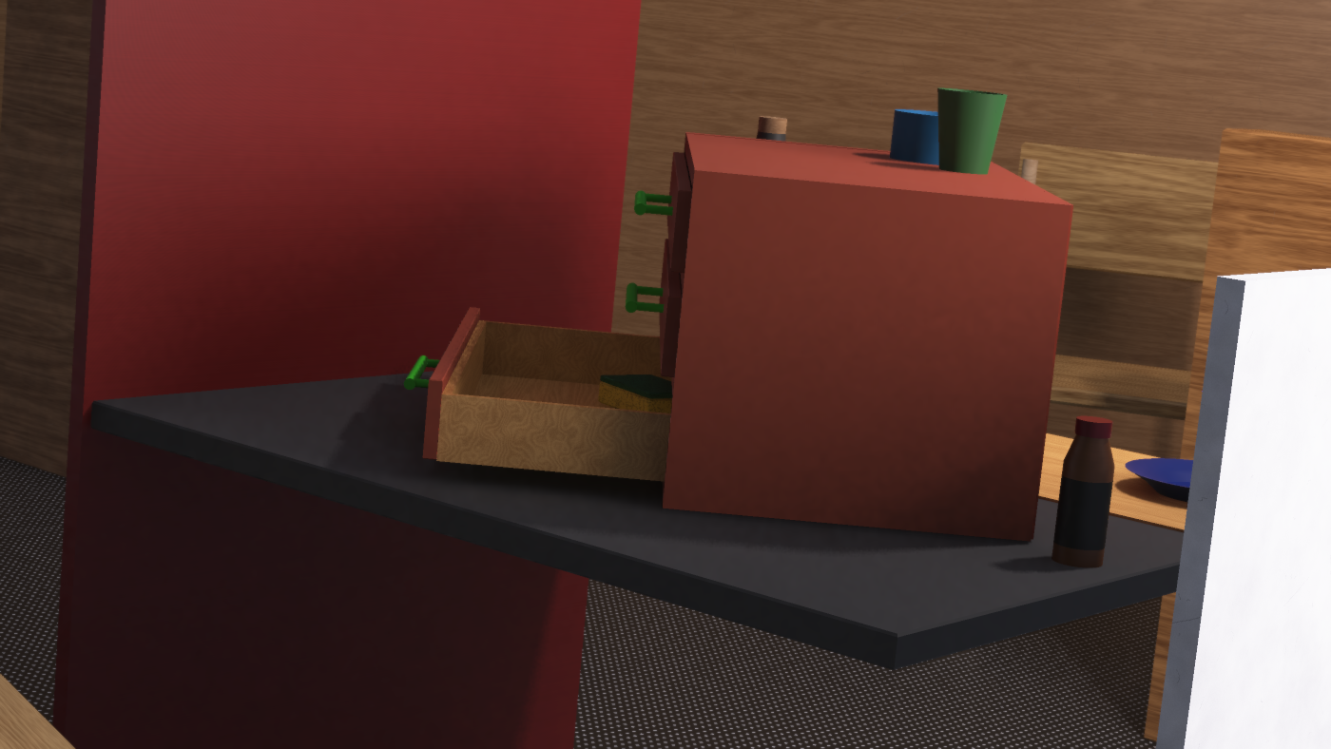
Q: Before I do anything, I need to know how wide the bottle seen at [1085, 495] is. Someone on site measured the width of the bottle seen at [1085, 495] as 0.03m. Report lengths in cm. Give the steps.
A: Physical size = 3.0 cm (your figure)
No estimate is needed, so the answer is 3.0 cm.
